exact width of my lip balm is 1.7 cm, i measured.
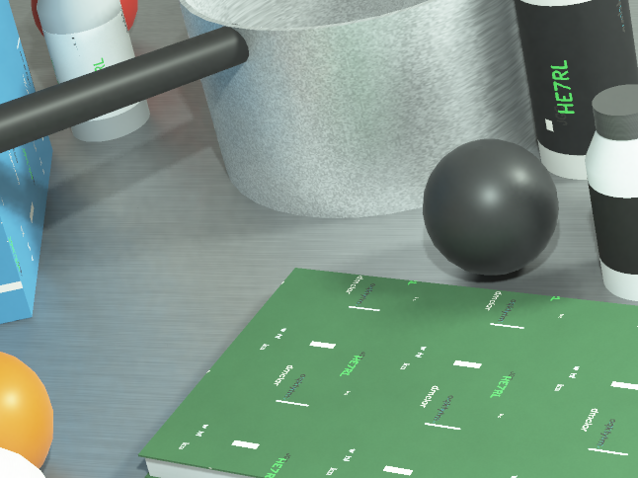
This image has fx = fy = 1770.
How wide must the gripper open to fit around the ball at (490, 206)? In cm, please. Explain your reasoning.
Distance from the camera ≈ 85.6 cm
Opposite edges: (423, 206), (558, 206)
Apparent size = 558 − 423 = 135 px
True size = distance from the camera × apparent size / focal length = 85.6 × 135 / 1770 = 6.5 cm
